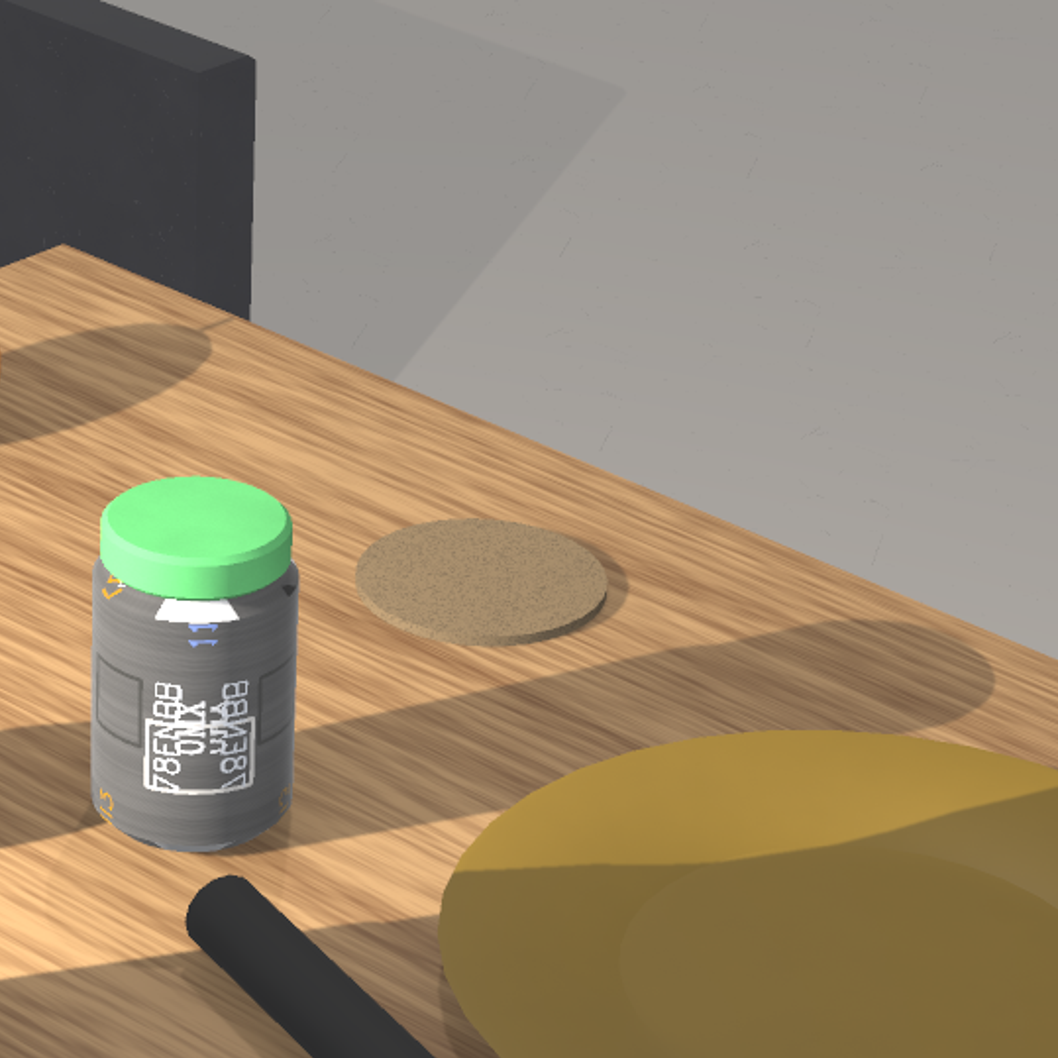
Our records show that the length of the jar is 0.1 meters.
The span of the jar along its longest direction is 0.1 meters.
